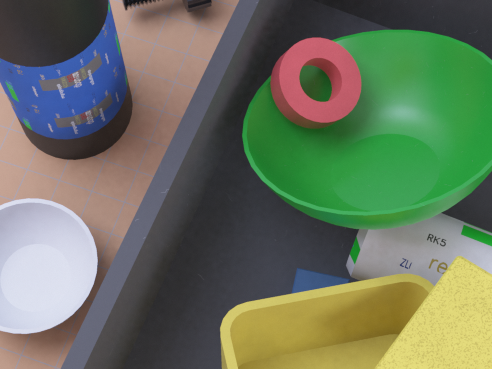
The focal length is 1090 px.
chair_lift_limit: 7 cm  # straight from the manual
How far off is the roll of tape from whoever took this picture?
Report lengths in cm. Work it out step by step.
Physical size ≈ 6.4 cm
Edges: (282, 113), (349, 53)
Size in pixels = sqrt((349 - 282)^2 + (113 - 53)^2) = 90 px
Depth = focal length * physical size / size in pixels = 1090 * 6.4 / 90 = 77.5 cm
